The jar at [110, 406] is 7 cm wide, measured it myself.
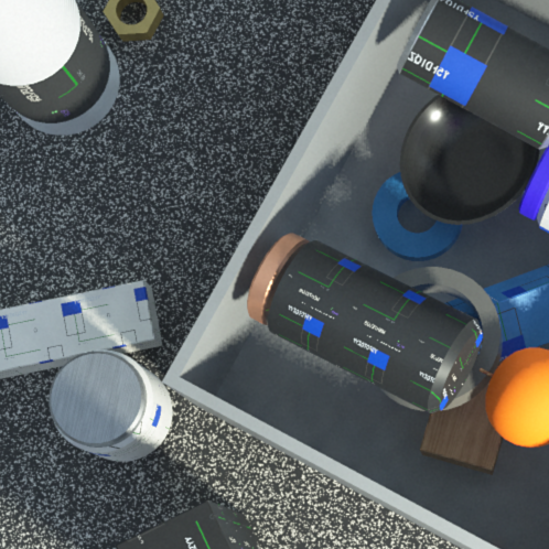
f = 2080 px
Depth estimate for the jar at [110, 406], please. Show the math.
Actual size ≈ 7.0 cm, as given
Endpoints: (88, 451), (132, 361)
Apparent size = √((132 − 88)² + (451 − 361)²) = 100 px
Depth = focal length × actual size / apparent size = 2080 × 7.0 / 100 = 145.6 cm
